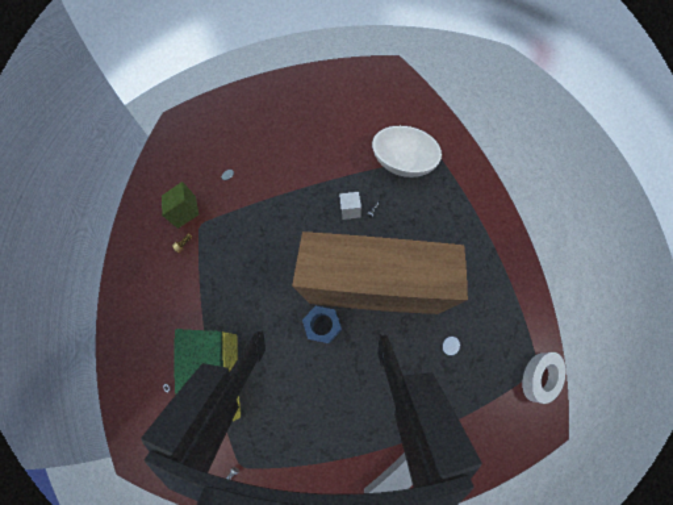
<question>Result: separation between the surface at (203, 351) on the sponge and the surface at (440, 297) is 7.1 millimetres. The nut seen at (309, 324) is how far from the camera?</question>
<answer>211 millimetres</answer>
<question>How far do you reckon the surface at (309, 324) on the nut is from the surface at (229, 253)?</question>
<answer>135 millimetres</answer>
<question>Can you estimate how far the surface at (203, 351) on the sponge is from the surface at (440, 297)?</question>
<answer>About 214 millimetres, going by the photo. Is 7.1 millimetres a typo?</answer>
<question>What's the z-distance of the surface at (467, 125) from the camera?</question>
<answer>1436 millimetres</answer>
